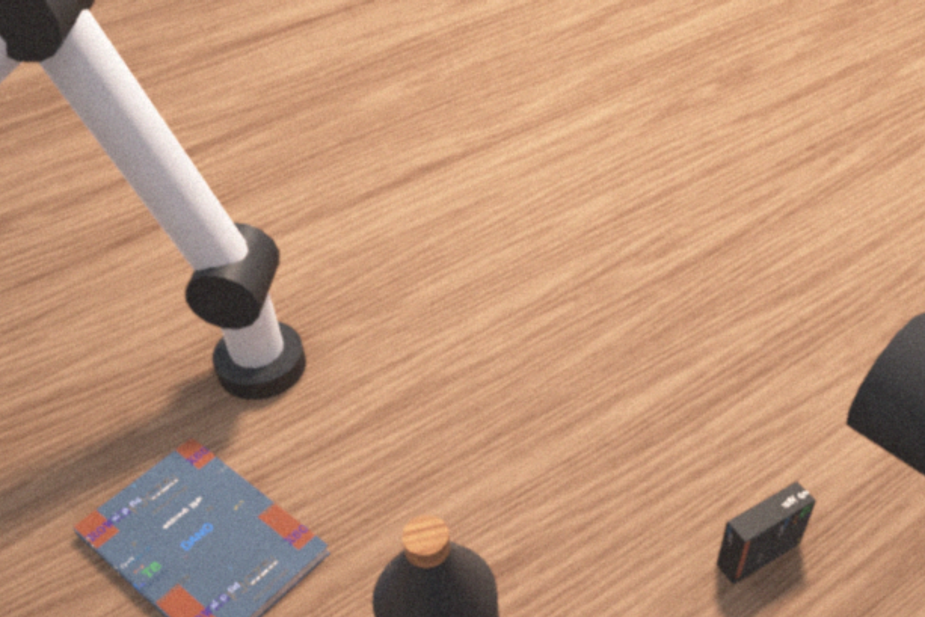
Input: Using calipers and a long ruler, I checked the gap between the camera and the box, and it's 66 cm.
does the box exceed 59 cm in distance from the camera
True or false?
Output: True
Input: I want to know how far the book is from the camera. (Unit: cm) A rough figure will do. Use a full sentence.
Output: The depth at the book is 70 cm.
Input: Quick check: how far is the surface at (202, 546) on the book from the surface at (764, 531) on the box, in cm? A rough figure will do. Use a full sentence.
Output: The vector from the surface at (202, 546) on the book to the surface at (764, 531) on the box has a length of 40 cm.
